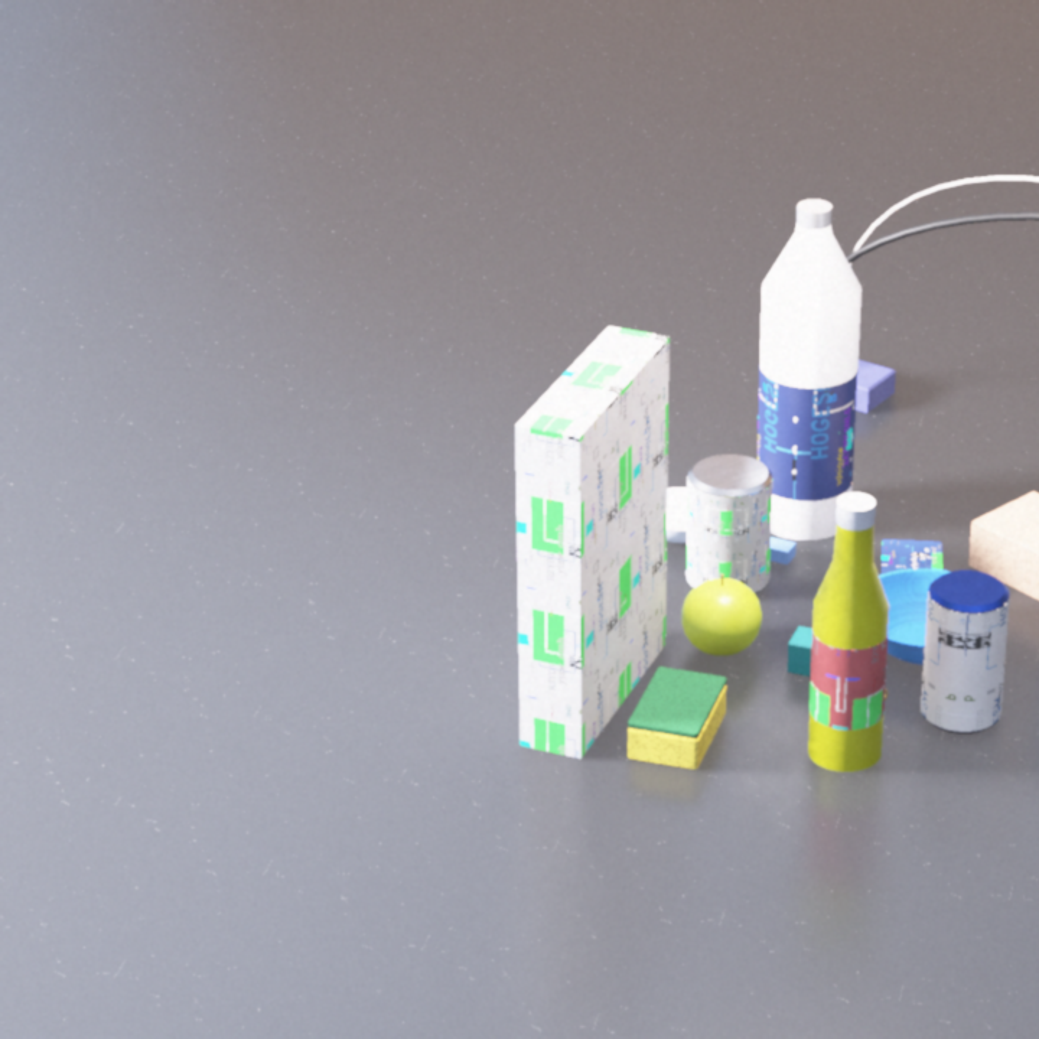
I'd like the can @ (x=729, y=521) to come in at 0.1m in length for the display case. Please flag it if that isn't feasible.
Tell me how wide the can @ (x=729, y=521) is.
0.07m
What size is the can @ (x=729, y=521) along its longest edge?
0.11m
